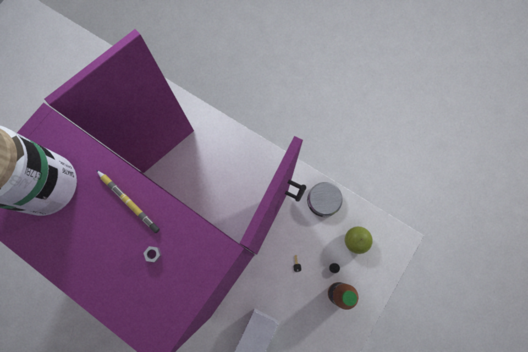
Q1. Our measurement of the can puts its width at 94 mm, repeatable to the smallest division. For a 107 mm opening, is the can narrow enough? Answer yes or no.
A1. Yes

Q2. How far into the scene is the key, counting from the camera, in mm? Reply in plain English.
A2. It's 1058 mm away.

